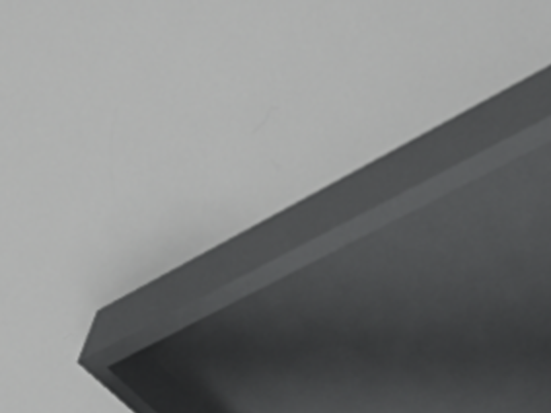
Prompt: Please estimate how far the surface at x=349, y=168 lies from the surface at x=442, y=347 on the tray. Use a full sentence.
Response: From the surface at x=442, y=347 on the tray to the surface at x=349, y=168 it is 4 centimeters.

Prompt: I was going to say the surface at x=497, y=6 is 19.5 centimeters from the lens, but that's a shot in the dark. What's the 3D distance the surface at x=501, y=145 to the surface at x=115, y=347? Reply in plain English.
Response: Straight-line distance, the surface at x=501, y=145 to the surface at x=115, y=347: 6.9 centimeters.

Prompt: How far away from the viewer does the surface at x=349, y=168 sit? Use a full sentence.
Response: The surface at x=349, y=168 has a depth from the camera of 11.7 centimeters.

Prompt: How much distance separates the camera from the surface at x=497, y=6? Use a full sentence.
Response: The camera sees the surface at x=497, y=6 at a depth of 10.3 centimeters.

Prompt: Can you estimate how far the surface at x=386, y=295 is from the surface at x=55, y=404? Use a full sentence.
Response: The distance from the surface at x=55, y=404 to the surface at x=386, y=295 is 7.2 centimeters.

